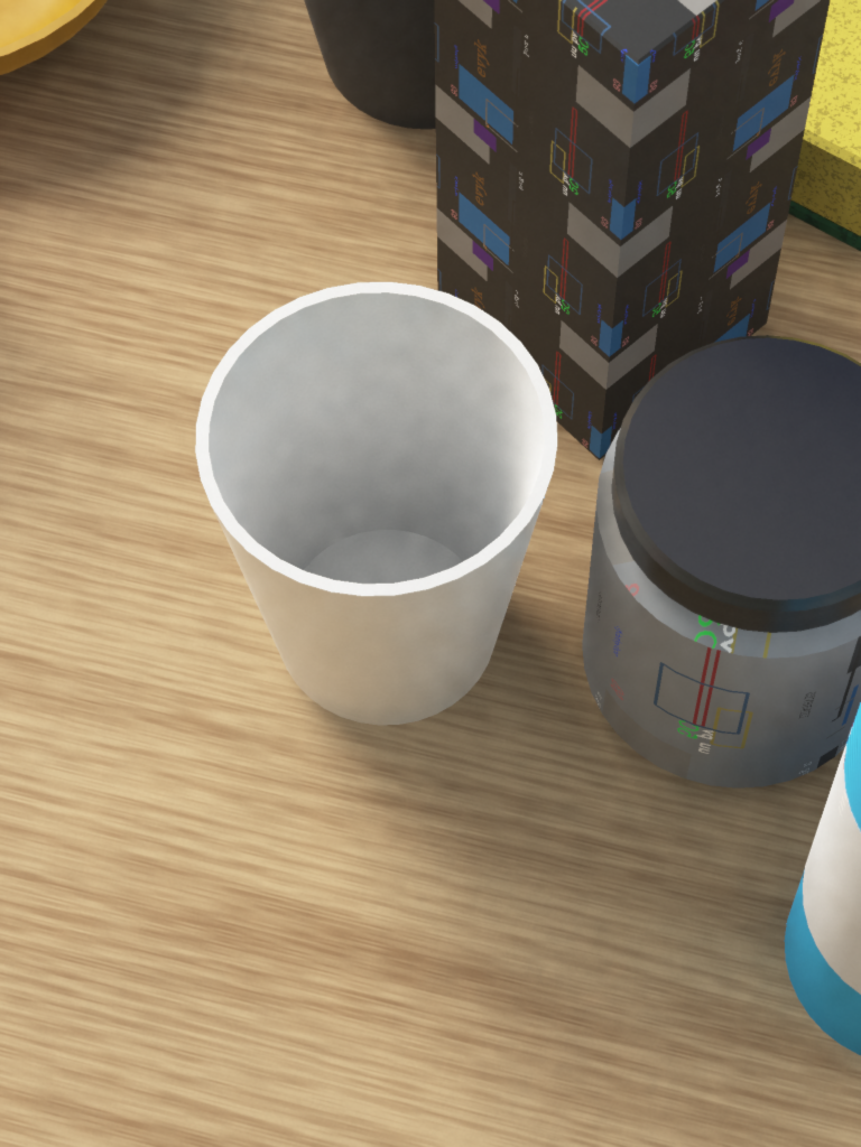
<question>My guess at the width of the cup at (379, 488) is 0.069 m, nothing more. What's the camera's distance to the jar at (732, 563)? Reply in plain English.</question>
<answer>Estimated at 0.599 m.</answer>
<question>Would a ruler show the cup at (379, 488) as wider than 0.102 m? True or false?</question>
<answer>false</answer>
